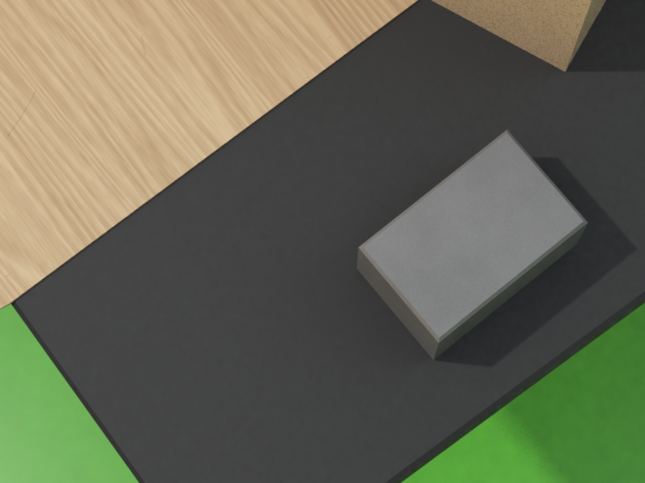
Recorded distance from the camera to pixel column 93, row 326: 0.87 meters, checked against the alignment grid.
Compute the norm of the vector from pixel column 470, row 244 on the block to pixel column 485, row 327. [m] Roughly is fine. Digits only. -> 0.05
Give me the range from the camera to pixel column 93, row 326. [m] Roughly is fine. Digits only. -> 0.87
